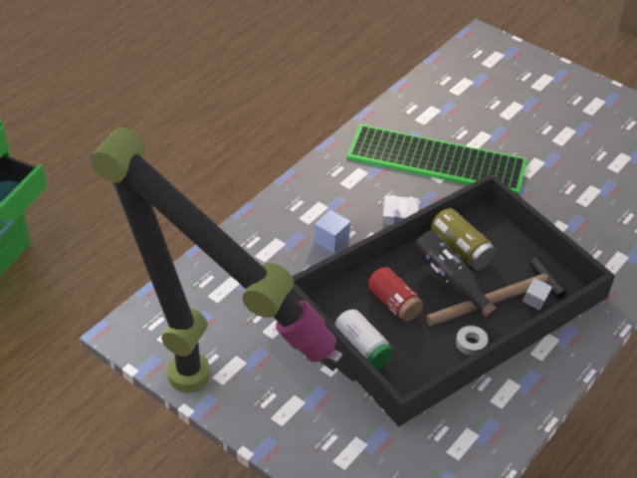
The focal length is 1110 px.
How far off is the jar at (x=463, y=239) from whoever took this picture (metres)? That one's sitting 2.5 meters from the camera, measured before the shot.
2.5 metres.
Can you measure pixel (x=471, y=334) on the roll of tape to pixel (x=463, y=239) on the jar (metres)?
~0.24 metres.
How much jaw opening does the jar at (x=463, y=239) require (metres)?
~0.07 metres.
